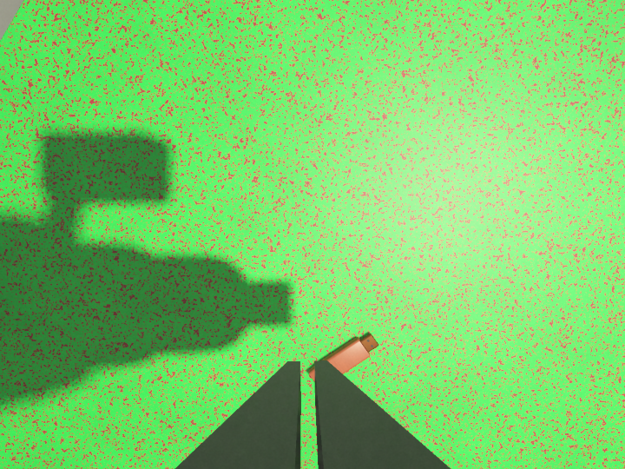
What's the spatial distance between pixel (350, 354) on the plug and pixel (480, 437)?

9.1 cm.

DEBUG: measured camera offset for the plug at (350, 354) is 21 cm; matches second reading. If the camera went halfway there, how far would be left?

10.5 cm.

